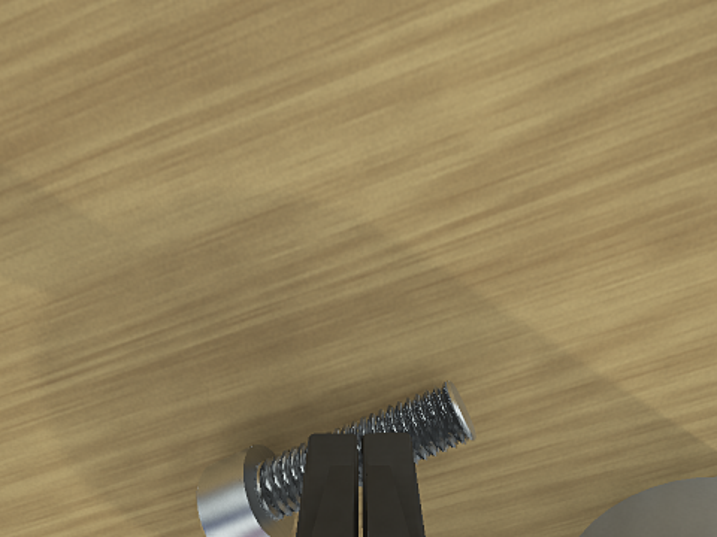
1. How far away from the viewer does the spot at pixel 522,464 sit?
I'd say 115 mm.
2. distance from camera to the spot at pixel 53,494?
I'd estimate 119 mm.
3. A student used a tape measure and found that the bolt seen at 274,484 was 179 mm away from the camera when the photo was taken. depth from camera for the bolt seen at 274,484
According to the information above, 179 mm.
